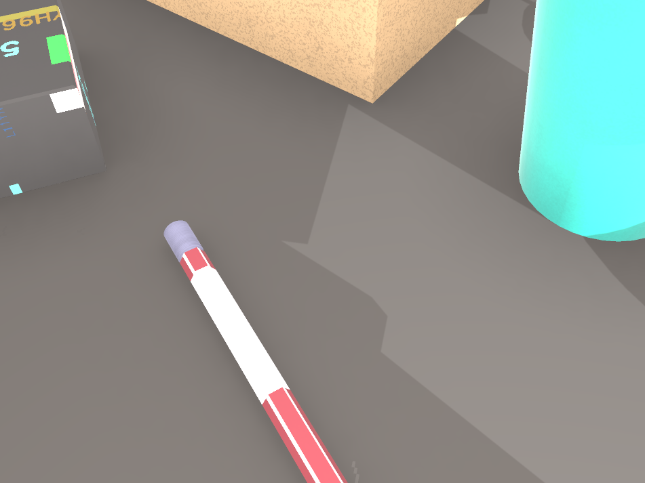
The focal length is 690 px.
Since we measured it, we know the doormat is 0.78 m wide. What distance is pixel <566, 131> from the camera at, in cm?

About 19.3 centimetres from the camera.

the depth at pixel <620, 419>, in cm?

Estimated at 18.1 centimetres.

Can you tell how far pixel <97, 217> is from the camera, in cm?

Roughly 22.9 centimetres.

